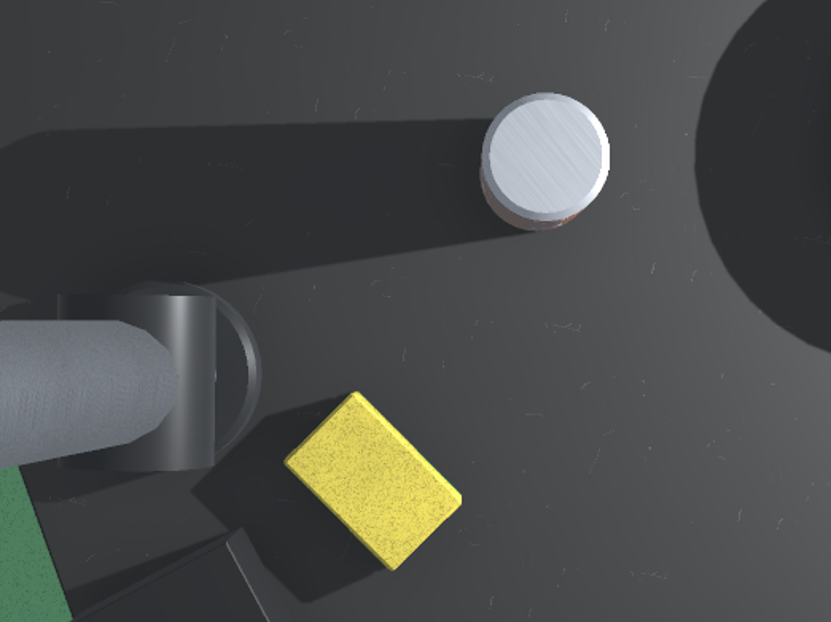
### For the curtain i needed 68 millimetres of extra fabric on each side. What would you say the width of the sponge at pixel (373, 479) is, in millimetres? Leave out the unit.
59

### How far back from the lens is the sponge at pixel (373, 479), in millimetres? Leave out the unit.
1045

